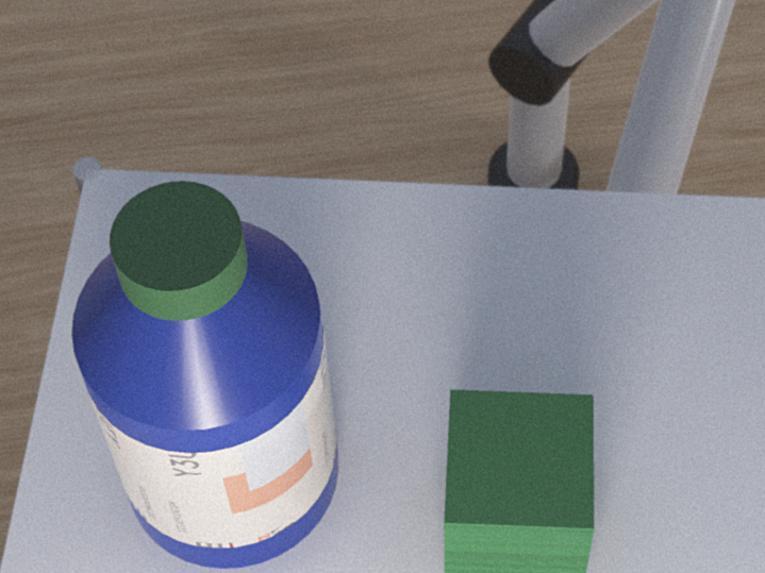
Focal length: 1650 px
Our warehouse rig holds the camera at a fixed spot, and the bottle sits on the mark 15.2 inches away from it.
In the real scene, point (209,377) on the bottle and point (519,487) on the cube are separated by 3.7 inches, point to point.
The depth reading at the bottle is 15.2 inches.
